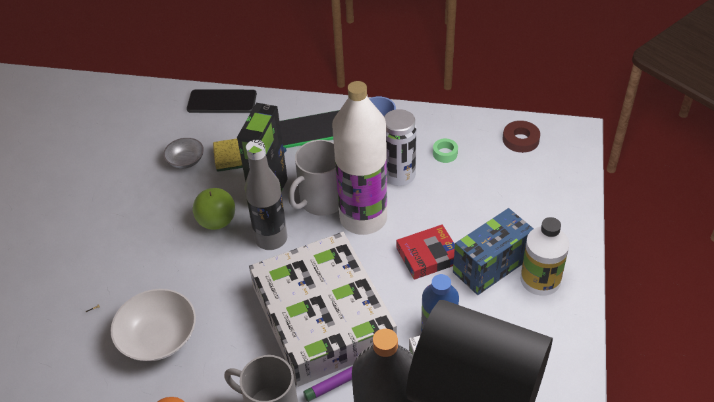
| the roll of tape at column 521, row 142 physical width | 0.07m. |
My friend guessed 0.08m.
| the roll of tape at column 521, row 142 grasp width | 0.07m. |
